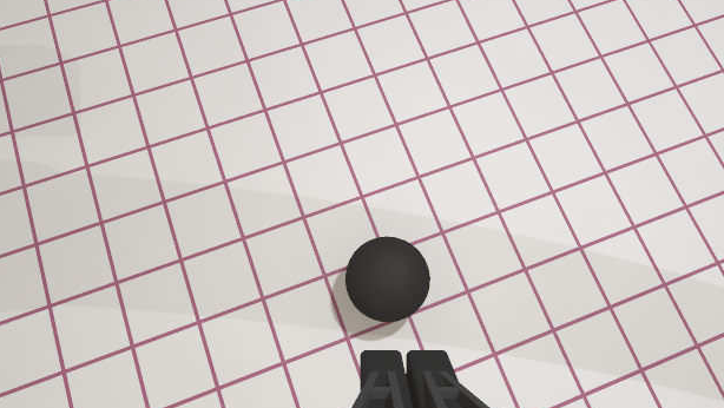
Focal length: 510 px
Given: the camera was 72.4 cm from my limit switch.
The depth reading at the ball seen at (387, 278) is 23.7 cm.
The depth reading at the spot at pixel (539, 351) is 27.3 cm.
